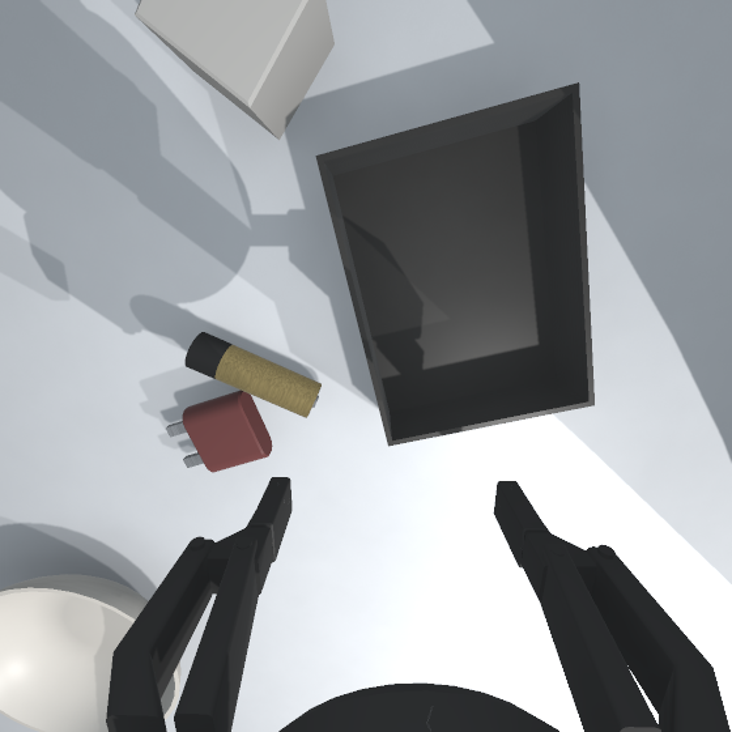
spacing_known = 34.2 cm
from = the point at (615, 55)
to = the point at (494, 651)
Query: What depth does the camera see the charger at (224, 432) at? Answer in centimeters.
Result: 18.7 cm
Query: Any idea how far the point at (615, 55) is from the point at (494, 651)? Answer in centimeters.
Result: 34.2 cm
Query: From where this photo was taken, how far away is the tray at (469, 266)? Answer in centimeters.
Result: 17.2 cm
